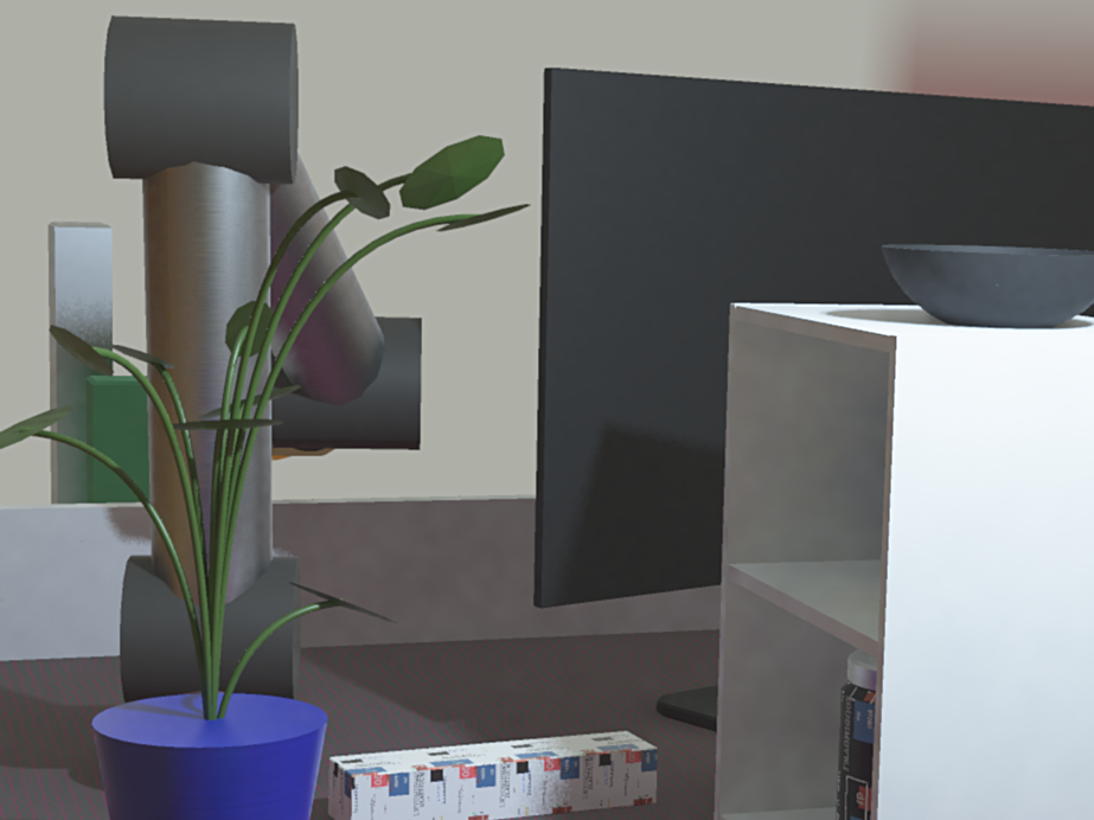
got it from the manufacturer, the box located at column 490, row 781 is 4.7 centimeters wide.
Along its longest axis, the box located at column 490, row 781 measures 19.7 centimeters.
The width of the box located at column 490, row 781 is 4.7 centimeters.
